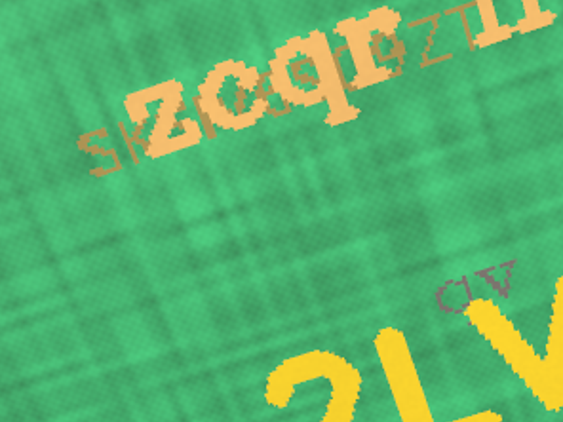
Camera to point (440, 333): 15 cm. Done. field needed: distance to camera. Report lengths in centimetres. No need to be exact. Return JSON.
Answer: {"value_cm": 15}
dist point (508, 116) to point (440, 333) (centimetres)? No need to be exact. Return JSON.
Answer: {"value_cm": 4}
